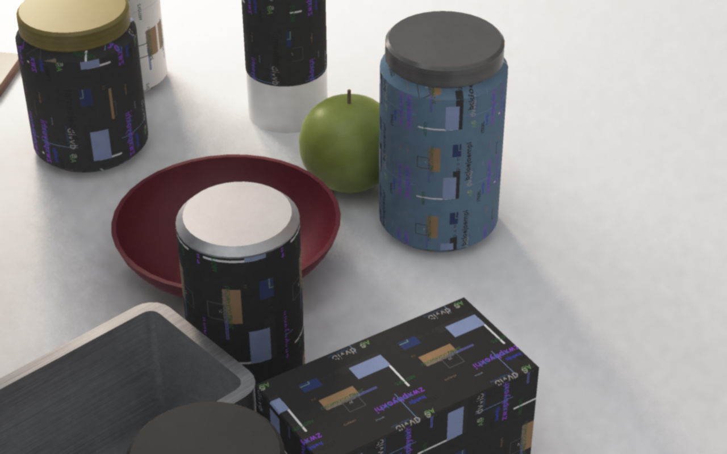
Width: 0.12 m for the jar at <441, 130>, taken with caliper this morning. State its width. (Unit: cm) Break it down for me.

Real size = 12.0 cm (from the question)
Answer: 12.0 cm
